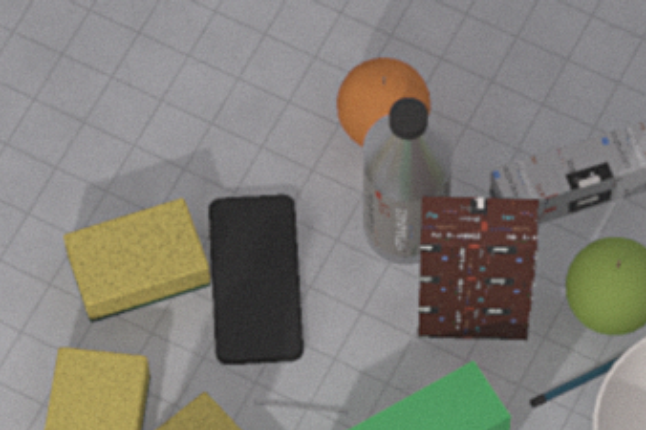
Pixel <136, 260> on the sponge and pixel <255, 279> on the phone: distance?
approx. 0.1 meters
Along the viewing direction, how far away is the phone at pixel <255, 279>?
approx. 2.56 meters
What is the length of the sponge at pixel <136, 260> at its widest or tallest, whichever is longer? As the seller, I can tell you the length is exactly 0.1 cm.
About 0.1 meters, going by the photo. Is 0.1 cm a typo?
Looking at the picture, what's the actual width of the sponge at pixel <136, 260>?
approx. 0.07 meters
